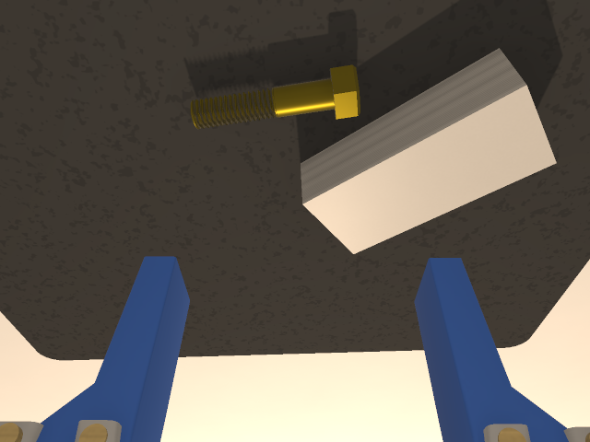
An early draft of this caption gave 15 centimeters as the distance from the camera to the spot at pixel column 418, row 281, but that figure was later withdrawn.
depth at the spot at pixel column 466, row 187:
15.5 centimeters
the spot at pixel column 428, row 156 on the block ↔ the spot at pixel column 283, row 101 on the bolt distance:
5 centimeters
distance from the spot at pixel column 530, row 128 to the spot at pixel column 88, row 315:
23.6 centimeters
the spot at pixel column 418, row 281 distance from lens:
23.5 centimeters
